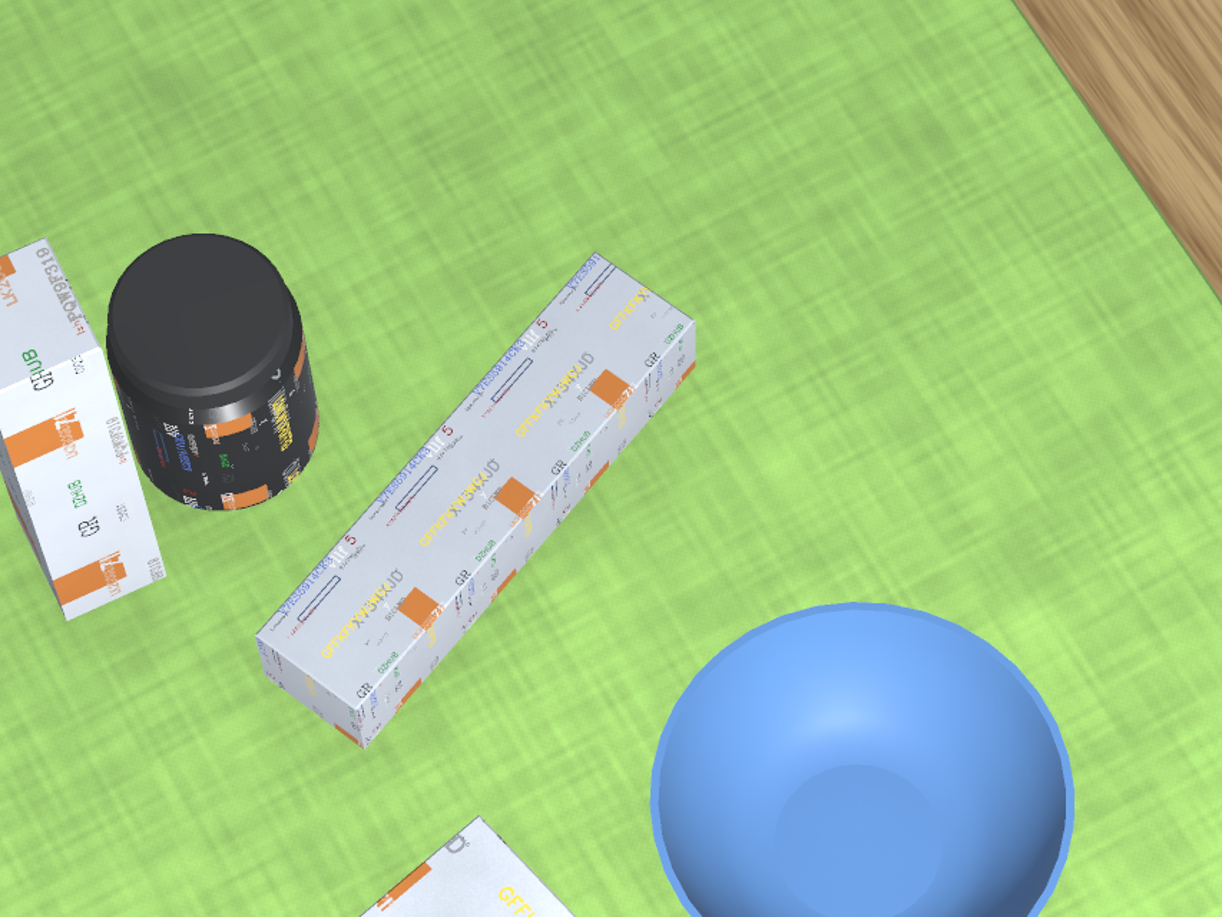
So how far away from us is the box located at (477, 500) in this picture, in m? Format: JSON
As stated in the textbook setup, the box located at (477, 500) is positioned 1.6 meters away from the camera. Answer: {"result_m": 1.6}
